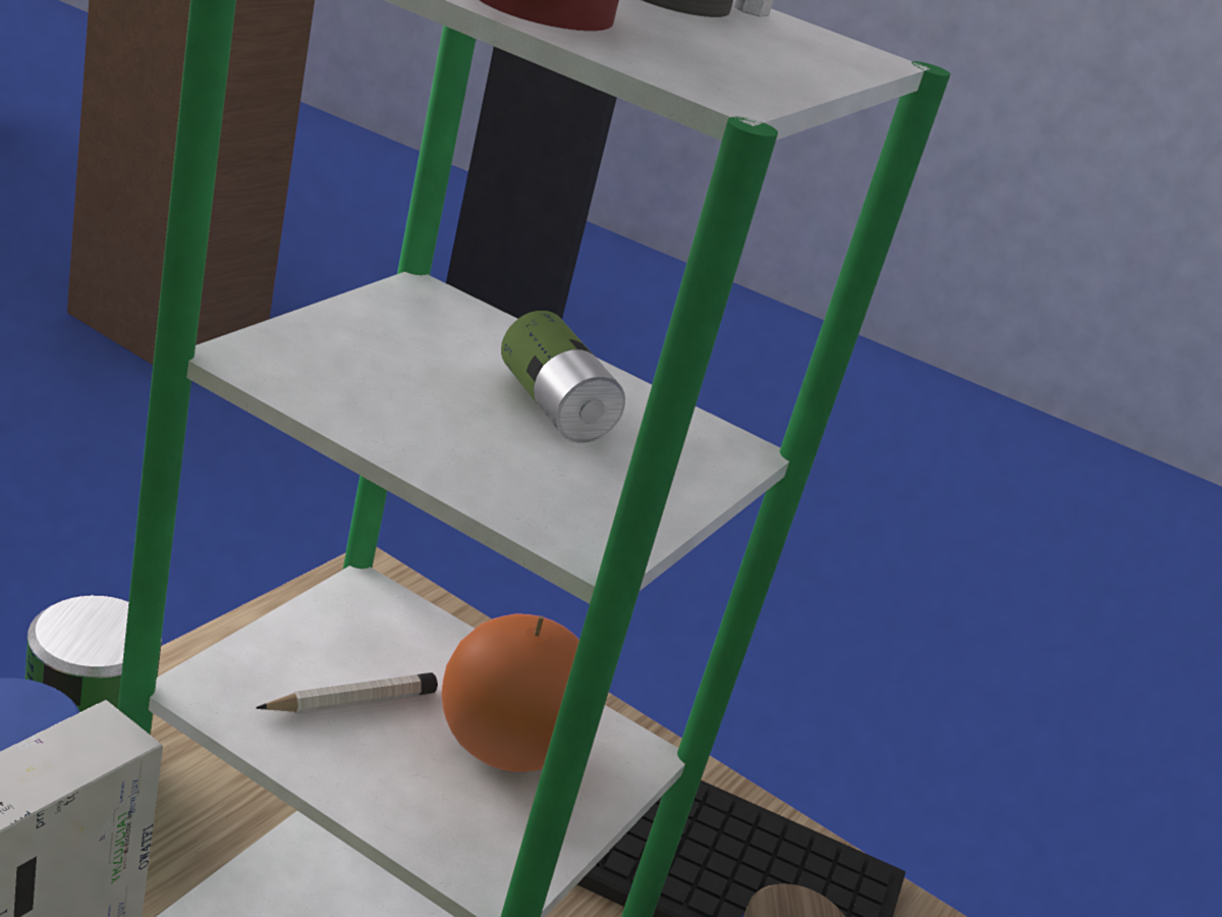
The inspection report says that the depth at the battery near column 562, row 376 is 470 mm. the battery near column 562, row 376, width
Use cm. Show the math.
Distance = 47.0 cm (from the question)
Endpoints: (533, 399), (591, 352)
Span in pixels = sqrt((591 - 533)^2 + (399 - 352)^2) = 75 px
Focal length ≈ 1510 px
Physical span = distance * span in pixels / focal length = 47.0 * 75 / 1510 = 2.3 cm
